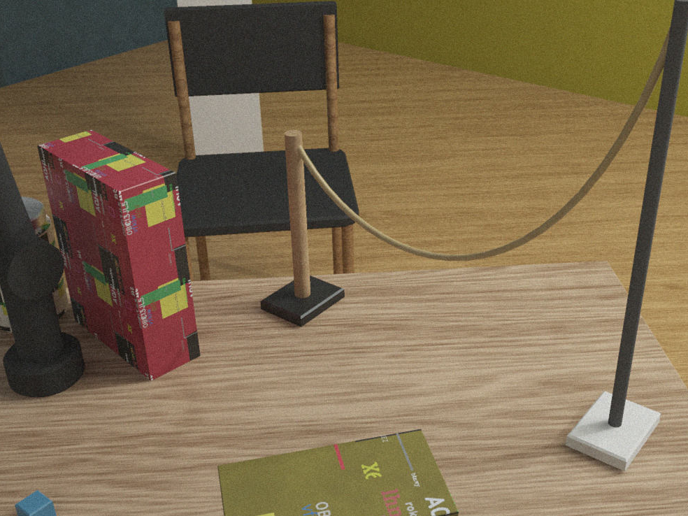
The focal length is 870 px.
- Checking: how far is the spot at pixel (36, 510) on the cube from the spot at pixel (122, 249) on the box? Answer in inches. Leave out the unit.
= 9.9
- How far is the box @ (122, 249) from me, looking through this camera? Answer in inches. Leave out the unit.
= 33.5
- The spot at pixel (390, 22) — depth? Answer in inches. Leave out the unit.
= 180.6
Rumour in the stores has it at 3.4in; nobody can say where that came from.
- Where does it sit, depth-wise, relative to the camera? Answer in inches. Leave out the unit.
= 180.6
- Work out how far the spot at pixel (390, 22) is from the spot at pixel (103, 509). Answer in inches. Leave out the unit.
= 162.2
